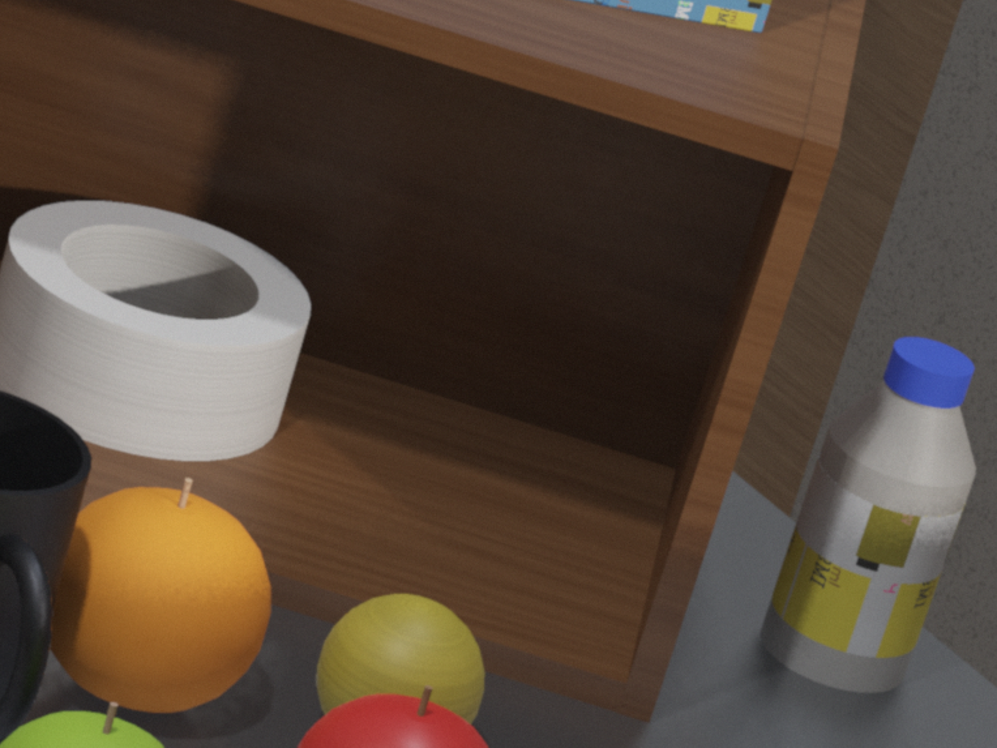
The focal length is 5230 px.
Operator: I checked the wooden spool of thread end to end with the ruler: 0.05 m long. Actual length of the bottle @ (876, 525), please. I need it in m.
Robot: Approximately 0.13 m
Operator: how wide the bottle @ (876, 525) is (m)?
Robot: Approximately 0.05 m
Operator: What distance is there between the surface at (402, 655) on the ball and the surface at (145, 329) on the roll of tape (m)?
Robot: Approximately 0.21 m
